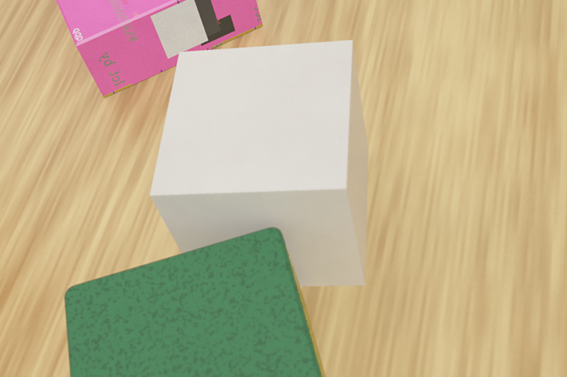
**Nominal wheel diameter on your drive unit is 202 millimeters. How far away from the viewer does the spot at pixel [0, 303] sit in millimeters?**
About 266 millimeters

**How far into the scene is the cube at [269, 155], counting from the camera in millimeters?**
About 215 millimeters

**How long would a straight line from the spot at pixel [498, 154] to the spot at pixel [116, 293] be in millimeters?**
About 132 millimeters

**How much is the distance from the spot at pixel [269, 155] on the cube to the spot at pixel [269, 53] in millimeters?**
About 38 millimeters

